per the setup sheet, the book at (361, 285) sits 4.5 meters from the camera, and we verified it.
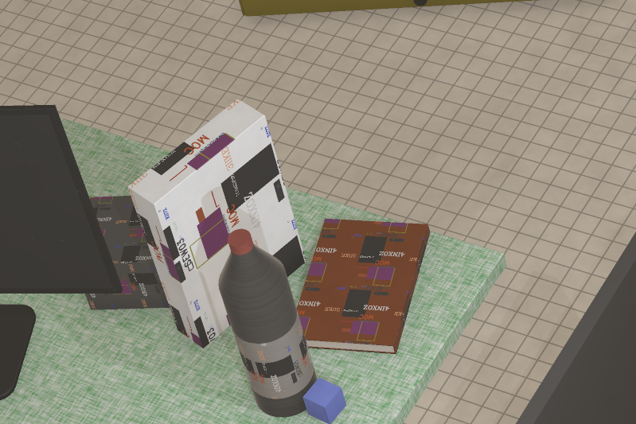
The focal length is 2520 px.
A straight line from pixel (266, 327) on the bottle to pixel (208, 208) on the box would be 0.3 meters long.
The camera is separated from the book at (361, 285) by 4.5 meters.
